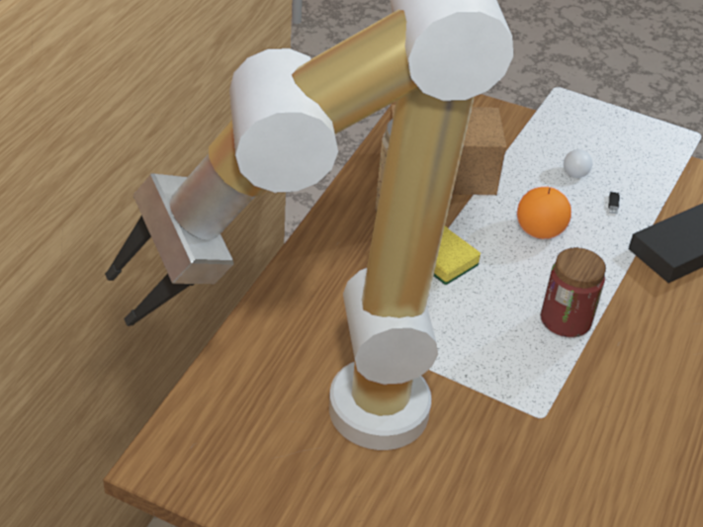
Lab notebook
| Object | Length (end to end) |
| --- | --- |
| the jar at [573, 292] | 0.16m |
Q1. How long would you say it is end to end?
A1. 0.16m

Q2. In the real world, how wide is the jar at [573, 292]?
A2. approx. 0.09m

